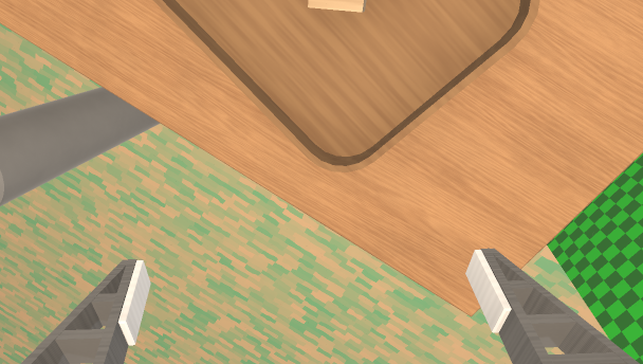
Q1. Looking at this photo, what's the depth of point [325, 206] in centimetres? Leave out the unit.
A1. 38.2

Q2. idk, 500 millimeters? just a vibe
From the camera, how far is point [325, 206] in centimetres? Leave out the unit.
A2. 38.2

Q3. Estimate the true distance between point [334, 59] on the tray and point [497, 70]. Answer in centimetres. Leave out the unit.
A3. 11.8

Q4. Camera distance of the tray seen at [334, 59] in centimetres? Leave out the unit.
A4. 33.1

